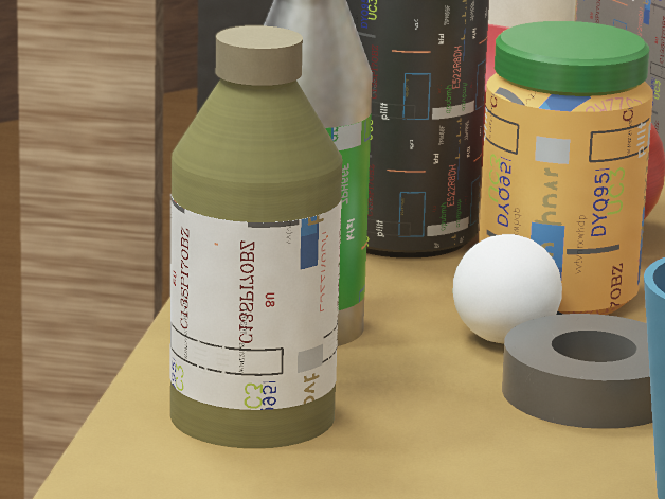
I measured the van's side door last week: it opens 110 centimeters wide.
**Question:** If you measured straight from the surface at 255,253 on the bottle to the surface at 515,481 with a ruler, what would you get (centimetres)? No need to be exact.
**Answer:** roughly 12 centimeters

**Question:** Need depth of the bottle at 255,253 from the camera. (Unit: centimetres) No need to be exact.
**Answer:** roughly 91 centimeters

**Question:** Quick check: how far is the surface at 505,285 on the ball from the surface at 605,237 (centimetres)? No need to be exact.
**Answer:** roughly 6 centimeters

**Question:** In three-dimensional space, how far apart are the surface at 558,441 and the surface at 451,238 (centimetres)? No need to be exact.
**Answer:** roughly 20 centimeters

